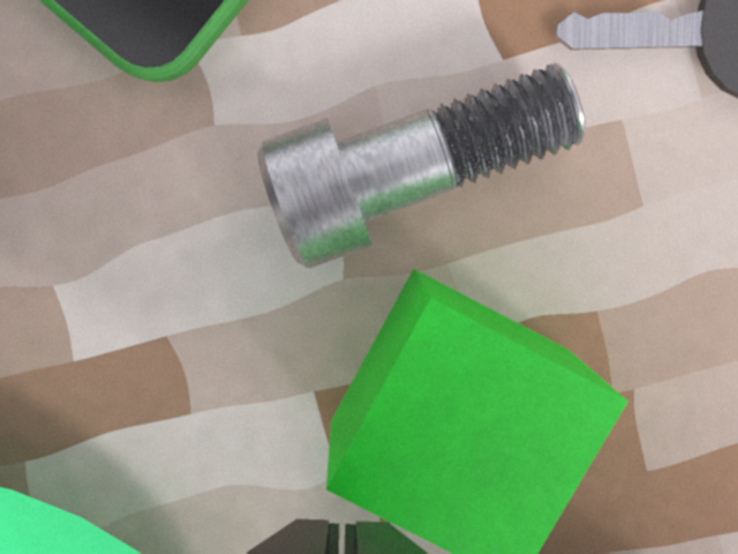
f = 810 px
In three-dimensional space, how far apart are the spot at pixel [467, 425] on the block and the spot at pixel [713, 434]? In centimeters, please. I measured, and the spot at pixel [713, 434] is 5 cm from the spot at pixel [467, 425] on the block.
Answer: 5 cm
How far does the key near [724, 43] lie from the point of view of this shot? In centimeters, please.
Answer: approx. 11.5 cm
